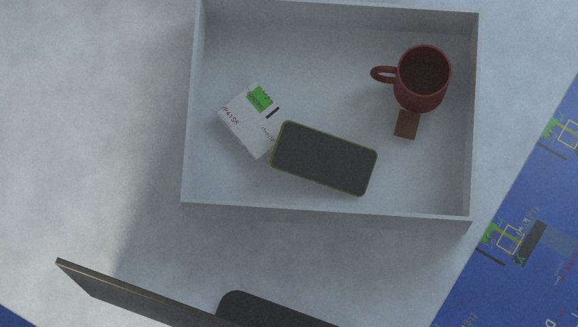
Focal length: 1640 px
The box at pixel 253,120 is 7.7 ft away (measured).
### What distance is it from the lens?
7.7 ft

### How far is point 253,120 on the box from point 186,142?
around 0.4 ft

